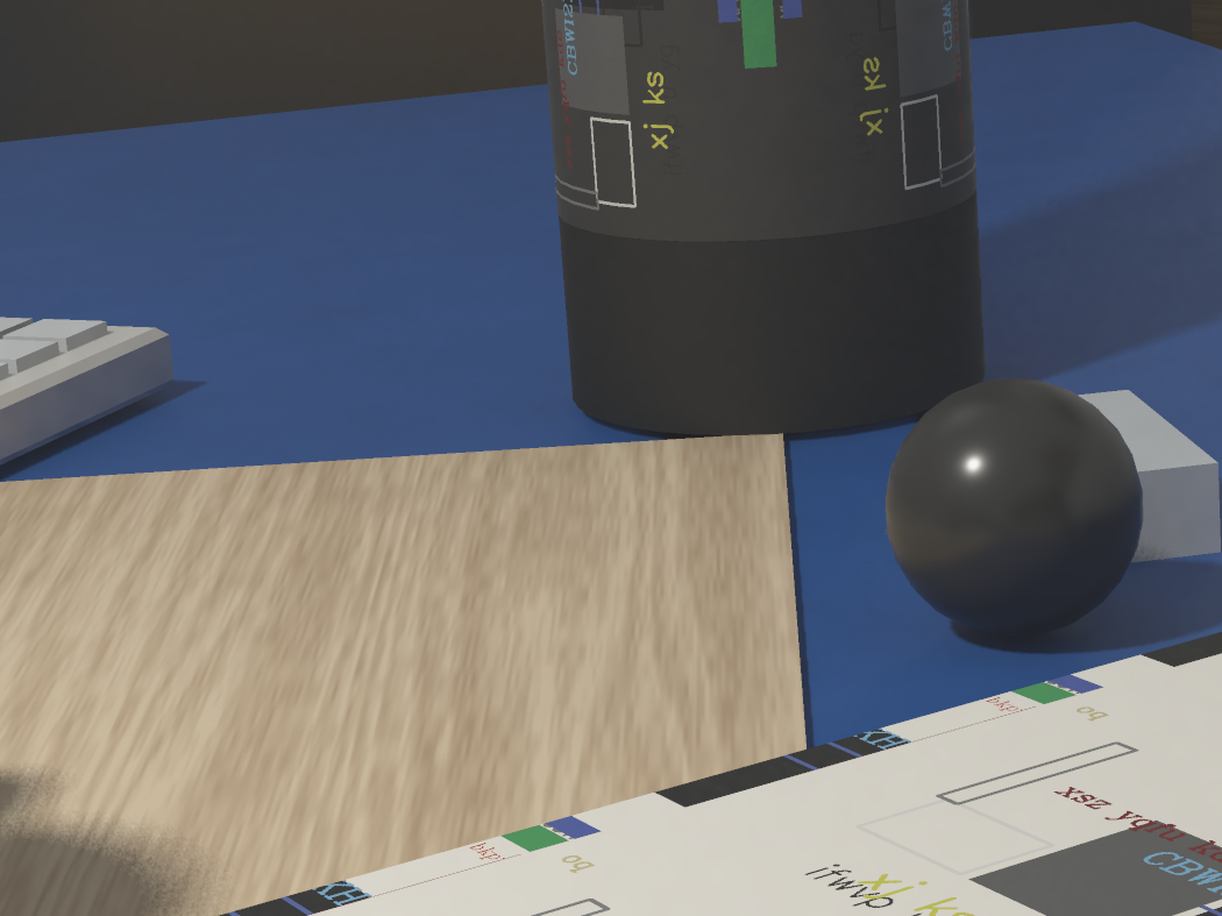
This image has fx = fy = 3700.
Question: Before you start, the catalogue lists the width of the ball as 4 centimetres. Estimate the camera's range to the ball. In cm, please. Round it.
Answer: 57

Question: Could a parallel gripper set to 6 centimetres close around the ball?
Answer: Yes

